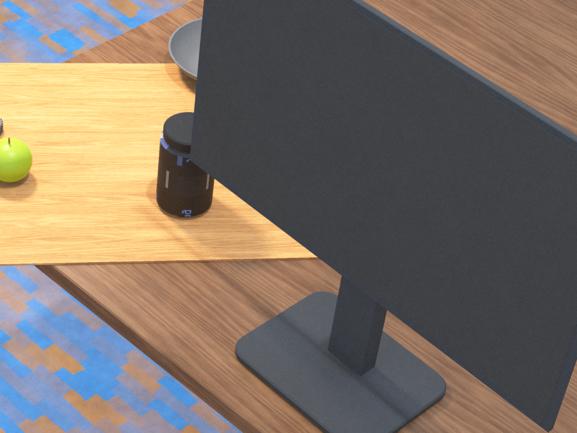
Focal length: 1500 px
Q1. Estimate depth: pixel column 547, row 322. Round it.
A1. roughly 1.5 m

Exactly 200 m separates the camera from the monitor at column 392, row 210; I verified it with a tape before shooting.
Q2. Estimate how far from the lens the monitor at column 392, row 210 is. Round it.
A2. About 1.6 m, going by the photo. Is 200 m a typo?

